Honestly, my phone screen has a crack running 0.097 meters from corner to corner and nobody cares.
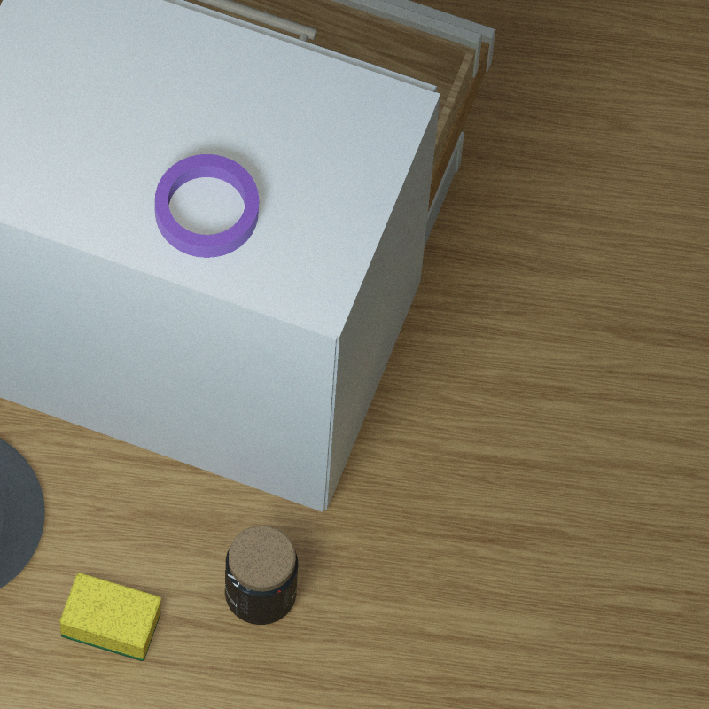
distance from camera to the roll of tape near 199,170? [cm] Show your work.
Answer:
Physical size ≈ 10.1 cm
Edges: (155, 206), (258, 206)
Apparent size = 258 − 155 = 103 px
Focal length ≈ 4630 px
Distance = focal length × physical size ÷ apparent size = 4630 × 10.1 ÷ 103 = 454.0 cm
